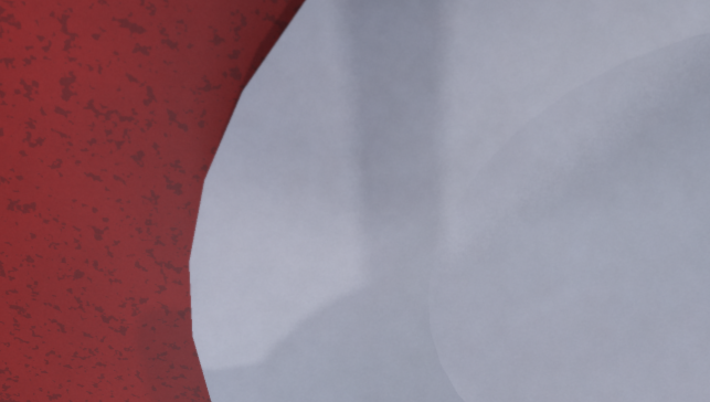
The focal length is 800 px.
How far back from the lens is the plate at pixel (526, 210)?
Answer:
About 5.9 in
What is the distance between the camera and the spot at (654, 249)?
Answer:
About 6 in
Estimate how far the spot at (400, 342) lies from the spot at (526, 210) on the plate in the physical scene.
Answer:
About 1.6 in
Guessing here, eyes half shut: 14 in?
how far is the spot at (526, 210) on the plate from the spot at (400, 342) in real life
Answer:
About 1.6 in
